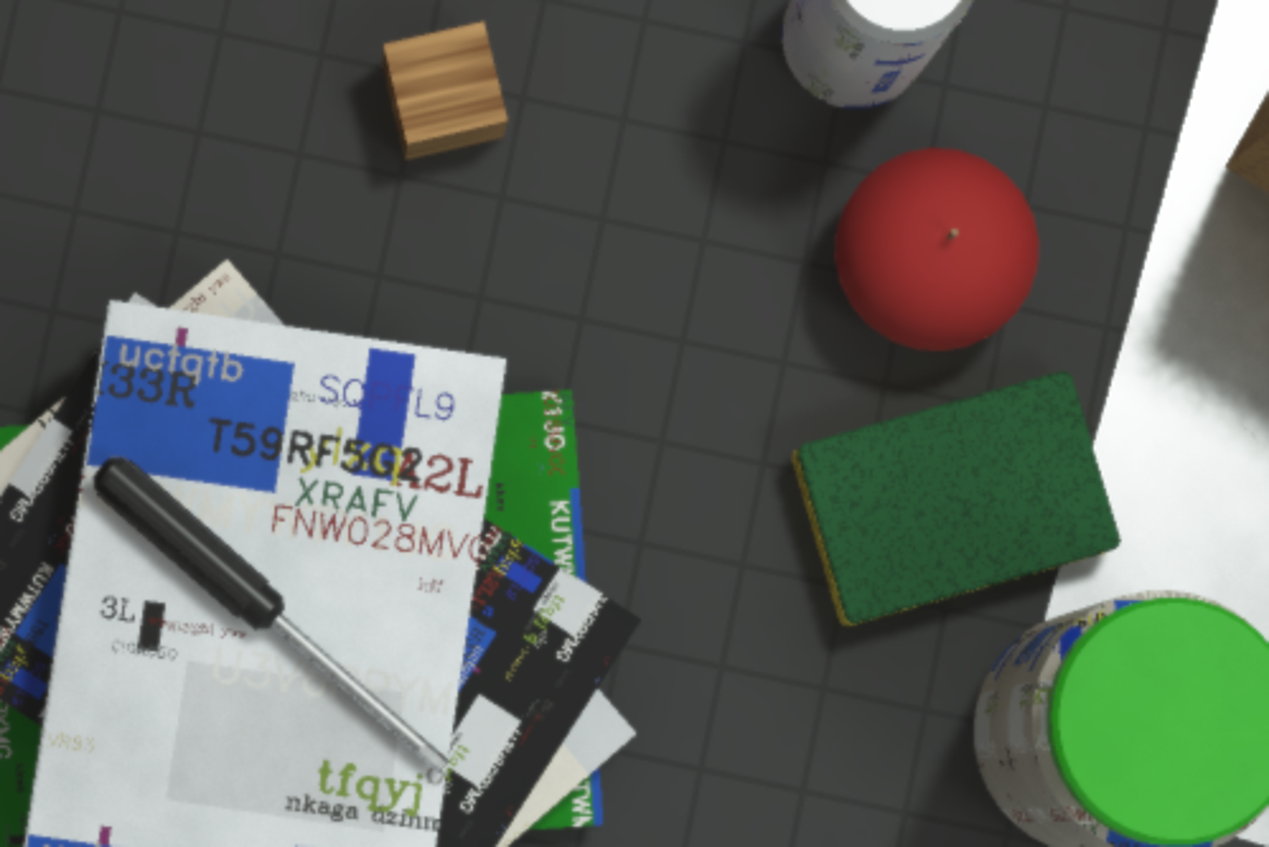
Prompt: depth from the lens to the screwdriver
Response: 1.43 meters

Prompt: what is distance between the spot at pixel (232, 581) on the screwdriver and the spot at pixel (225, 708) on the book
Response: 0.04 meters

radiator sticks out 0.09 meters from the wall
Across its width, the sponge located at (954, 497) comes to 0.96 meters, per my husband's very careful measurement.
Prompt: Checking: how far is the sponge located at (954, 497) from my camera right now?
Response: 1.51 meters

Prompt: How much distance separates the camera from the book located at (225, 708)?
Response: 1.44 meters

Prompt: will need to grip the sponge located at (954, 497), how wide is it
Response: That 0.96 meters doesn't fit this picture. I'd estimate 0.07 meters.

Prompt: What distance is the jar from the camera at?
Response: 1.38 meters

